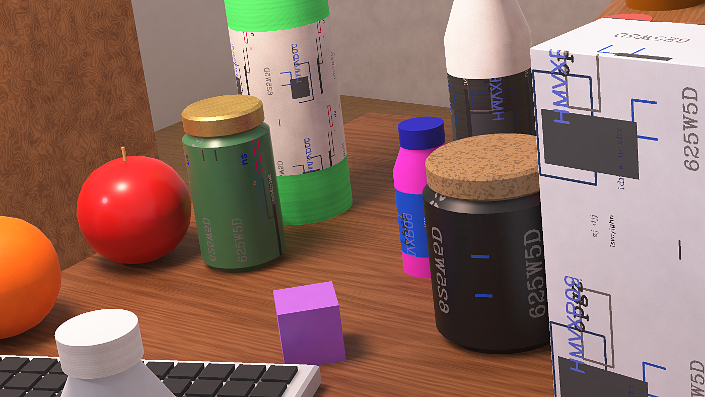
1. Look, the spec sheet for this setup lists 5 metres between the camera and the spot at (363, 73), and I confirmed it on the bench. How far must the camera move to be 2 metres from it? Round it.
3 metres
